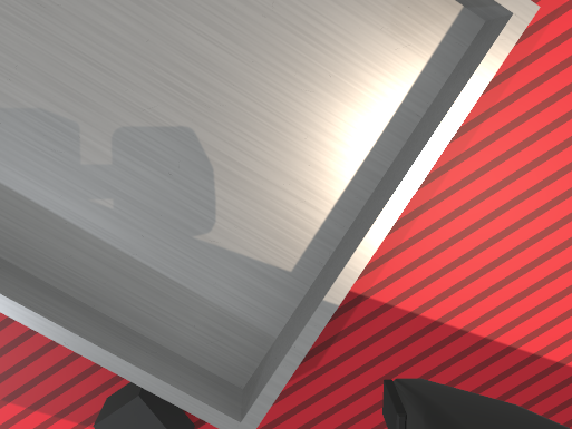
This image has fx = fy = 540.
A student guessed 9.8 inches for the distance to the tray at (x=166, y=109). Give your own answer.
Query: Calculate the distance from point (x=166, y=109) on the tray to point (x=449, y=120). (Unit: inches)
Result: Straight line: 4.9 inches.
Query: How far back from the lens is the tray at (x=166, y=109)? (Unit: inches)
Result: About 9.6 inches from the camera.
